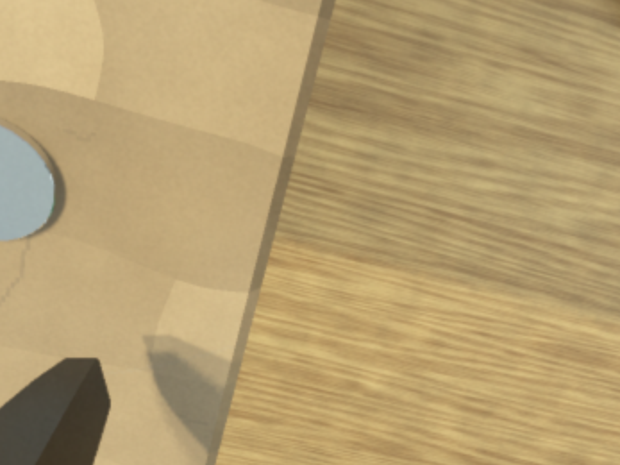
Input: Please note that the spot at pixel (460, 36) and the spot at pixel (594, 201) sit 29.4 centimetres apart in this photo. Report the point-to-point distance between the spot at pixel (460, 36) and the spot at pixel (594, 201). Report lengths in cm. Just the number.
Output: 29.4
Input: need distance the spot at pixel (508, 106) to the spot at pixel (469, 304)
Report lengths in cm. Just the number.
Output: 31.9
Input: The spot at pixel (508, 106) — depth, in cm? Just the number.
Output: 115.8
